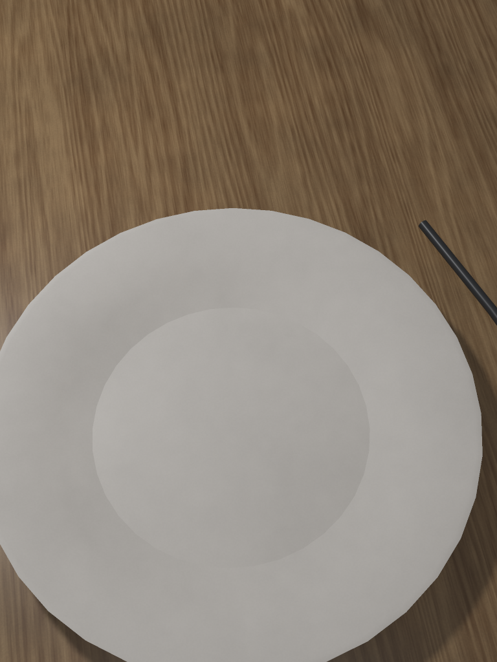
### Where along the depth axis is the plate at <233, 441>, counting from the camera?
approximately 44.3 cm

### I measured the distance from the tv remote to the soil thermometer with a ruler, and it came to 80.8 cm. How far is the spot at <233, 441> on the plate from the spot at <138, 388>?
approximately 5.7 cm

